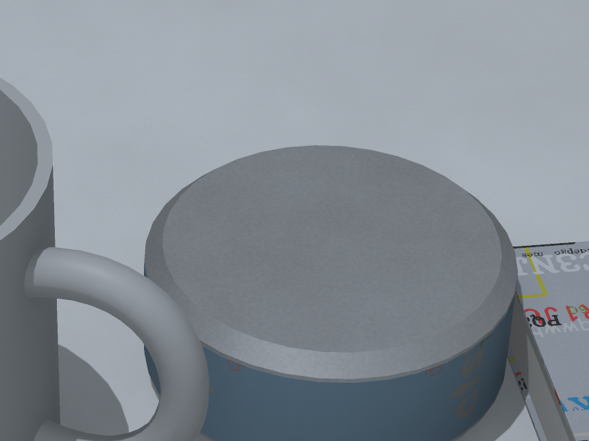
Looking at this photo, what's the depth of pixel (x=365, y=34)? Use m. roughly 0.641 meters
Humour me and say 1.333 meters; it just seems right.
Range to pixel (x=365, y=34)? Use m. roughly 0.641 meters
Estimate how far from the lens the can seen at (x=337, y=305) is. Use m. roughly 0.485 meters
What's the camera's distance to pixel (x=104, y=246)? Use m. roughly 0.556 meters
